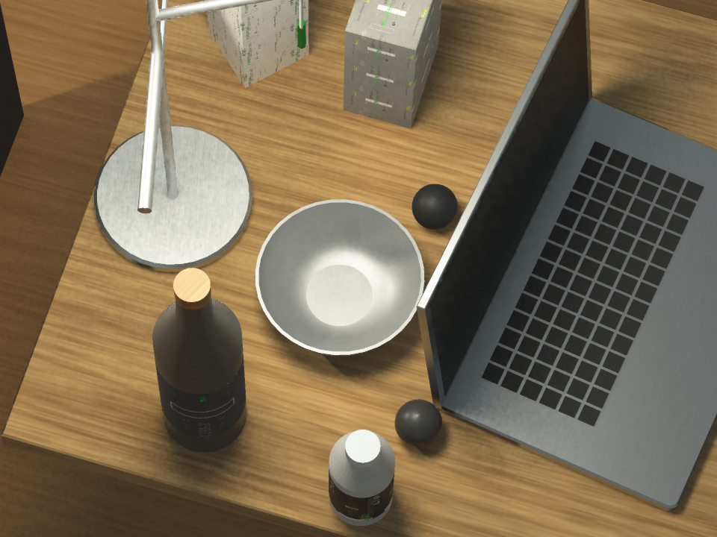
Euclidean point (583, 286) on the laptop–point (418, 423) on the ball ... 0.7 feet.
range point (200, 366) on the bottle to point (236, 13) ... 1.2 feet.
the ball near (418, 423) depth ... 8.4 feet.
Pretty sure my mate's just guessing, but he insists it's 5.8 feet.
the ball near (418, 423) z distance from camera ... 8.4 feet.
